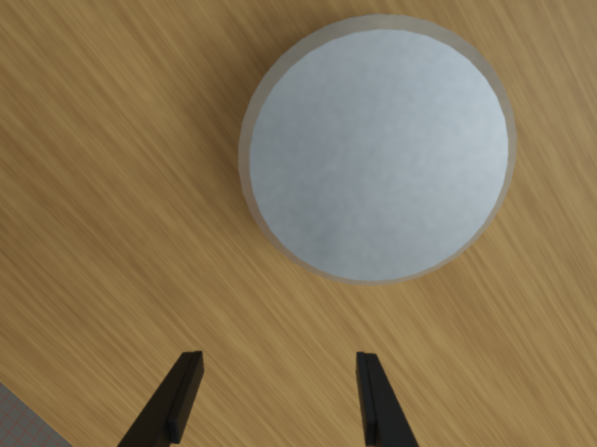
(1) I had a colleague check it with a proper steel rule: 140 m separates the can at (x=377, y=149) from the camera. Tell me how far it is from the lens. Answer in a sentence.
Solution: It looks closer to 140 millimetres, so I'd double-check that 140 m.
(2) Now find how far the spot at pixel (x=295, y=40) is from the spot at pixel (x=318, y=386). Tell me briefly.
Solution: Approximately 148 millimetres.
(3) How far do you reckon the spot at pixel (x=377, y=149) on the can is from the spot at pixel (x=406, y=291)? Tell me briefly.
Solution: Roughly 79 millimetres in a straight line.
